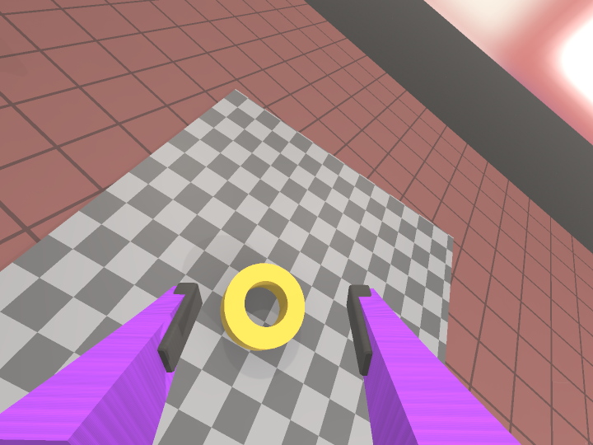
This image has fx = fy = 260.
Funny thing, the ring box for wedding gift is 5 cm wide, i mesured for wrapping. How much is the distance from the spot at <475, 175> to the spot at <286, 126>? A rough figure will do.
34 cm

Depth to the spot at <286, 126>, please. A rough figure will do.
31 cm

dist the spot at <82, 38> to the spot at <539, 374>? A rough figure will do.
59 cm

